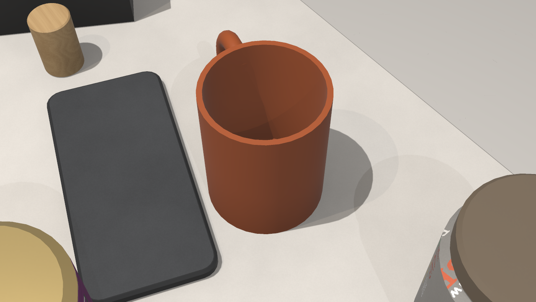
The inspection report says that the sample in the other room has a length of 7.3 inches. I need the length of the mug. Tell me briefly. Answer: I'd put the mug at 4.2 inches.
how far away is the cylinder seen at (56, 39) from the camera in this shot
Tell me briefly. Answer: It's roughly 16.7 inches from the lens.
